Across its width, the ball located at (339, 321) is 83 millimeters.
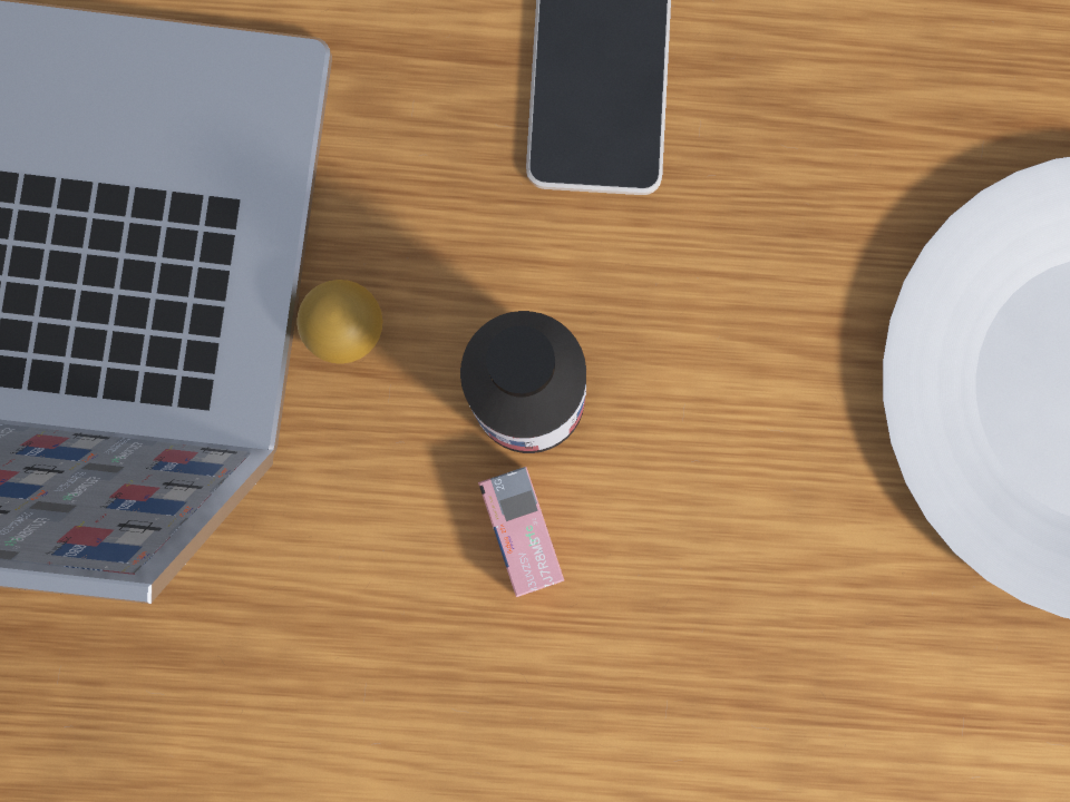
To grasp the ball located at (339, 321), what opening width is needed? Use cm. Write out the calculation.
Real size = 8.3 cm (given)
Answer: 8.3 cm
